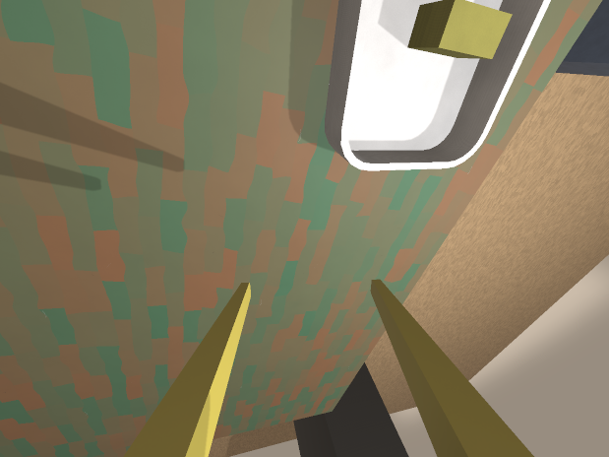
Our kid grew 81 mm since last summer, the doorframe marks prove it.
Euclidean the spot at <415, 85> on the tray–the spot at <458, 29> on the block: 58 mm
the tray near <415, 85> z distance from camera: 243 mm
